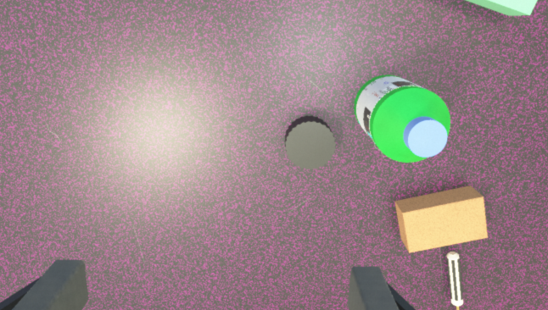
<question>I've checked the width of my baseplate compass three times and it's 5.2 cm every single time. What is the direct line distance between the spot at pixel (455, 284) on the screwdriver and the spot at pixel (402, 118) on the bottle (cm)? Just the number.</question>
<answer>26.9</answer>
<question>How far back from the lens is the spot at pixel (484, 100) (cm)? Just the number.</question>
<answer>45.1</answer>
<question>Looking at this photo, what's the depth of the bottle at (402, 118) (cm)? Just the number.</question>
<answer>34.3</answer>
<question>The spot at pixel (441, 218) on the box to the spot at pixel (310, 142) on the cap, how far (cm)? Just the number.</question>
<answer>16.7</answer>
